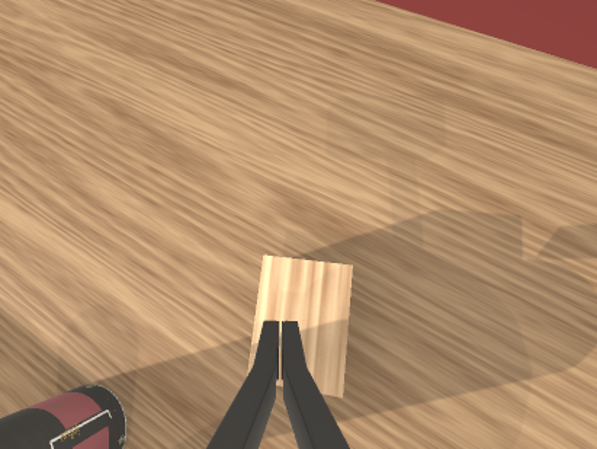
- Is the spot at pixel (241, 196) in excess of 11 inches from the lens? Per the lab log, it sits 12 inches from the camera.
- yes
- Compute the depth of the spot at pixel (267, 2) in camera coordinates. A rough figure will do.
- 13 inches
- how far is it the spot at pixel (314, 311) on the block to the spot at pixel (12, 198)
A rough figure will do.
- 14 inches
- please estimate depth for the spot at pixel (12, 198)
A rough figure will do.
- 13 inches
